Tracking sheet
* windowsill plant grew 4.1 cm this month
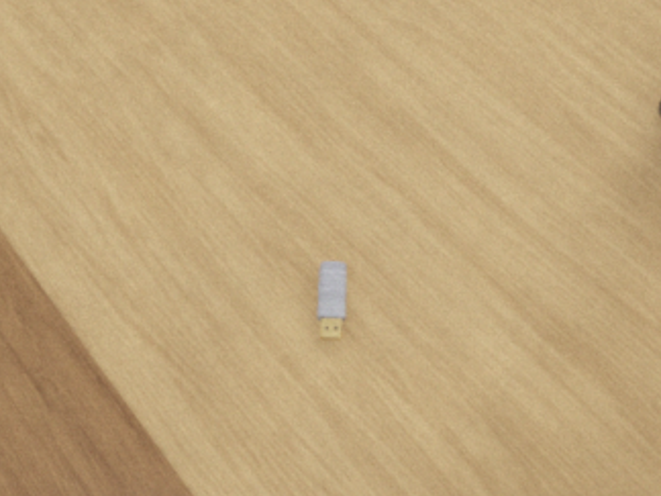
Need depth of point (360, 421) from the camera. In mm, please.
roughly 379 millimeters
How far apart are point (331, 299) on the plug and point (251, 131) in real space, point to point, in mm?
roughly 138 millimeters
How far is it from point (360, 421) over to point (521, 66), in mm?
roughly 278 millimeters
